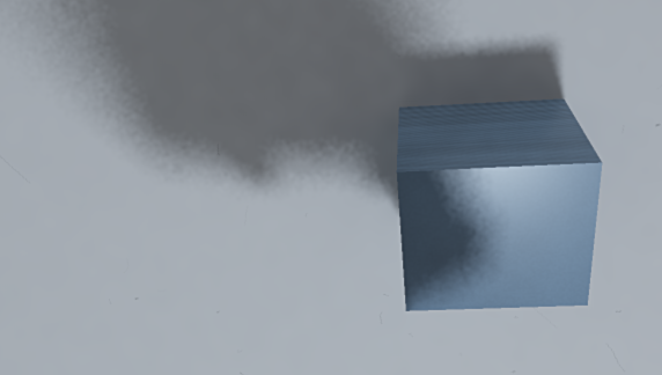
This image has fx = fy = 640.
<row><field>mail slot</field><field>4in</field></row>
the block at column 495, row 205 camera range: 6.1in
